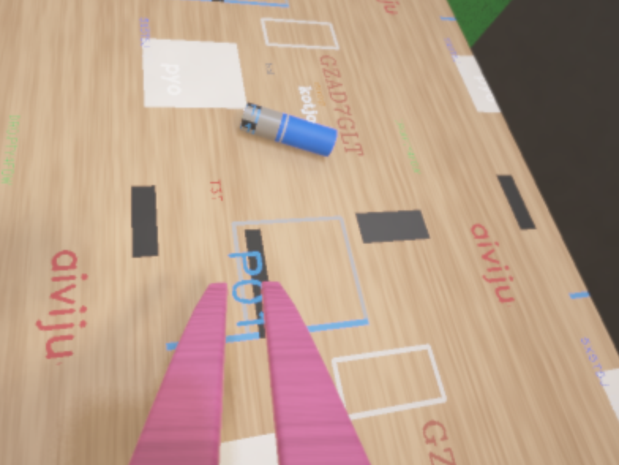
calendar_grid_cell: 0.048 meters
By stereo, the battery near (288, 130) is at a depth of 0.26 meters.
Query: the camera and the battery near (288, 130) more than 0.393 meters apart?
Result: No
